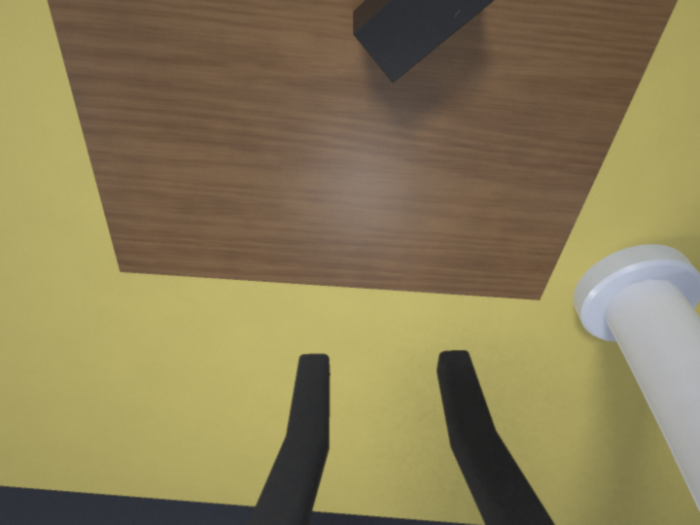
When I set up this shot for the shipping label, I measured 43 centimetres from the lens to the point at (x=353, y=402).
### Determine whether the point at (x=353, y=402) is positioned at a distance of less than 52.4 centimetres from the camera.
Yes.

